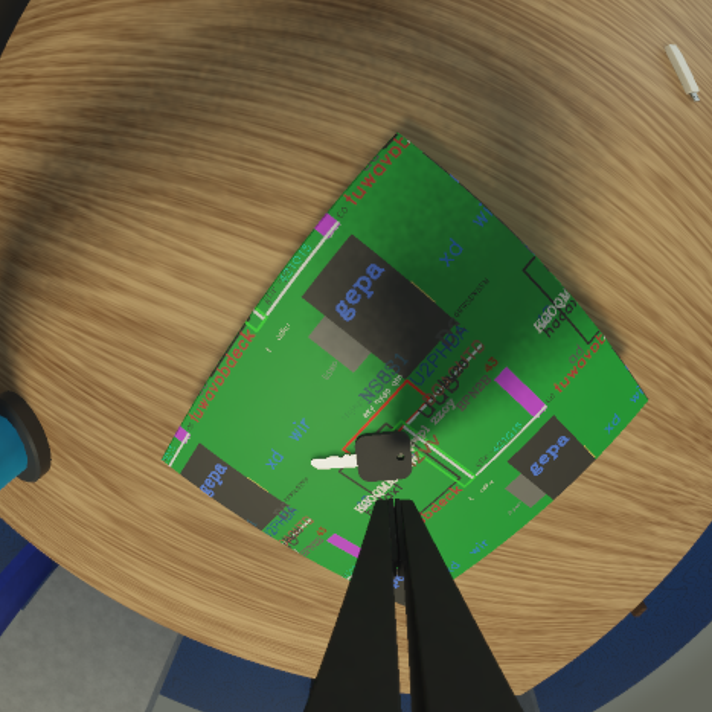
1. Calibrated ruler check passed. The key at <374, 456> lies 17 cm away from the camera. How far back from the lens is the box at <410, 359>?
about 15.8 cm
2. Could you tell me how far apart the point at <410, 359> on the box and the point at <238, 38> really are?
about 21.9 cm
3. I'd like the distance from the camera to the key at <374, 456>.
17 cm
